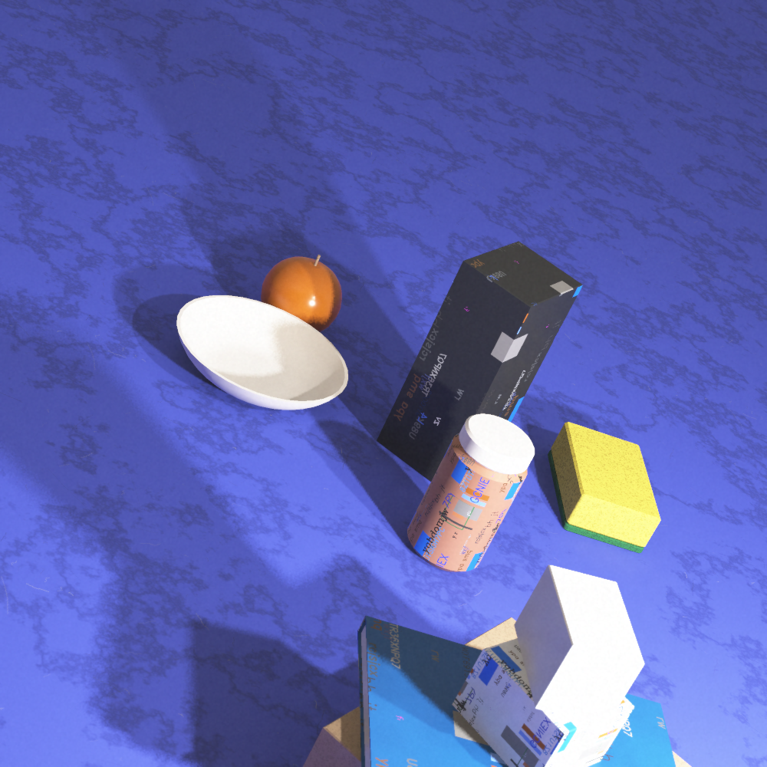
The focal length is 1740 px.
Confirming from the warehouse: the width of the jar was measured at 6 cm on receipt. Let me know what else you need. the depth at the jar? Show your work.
True span ≈ 6.0 cm (from the question)
Endpoints: (434, 474), (506, 511)
Span in the image = sqrt((506 - 434)^2 + (511 - 474)^2) = 81 px
Distance from the camera = focal length * true span / span in the image = 1740 * 6.0 / 81 = 128.9 cm
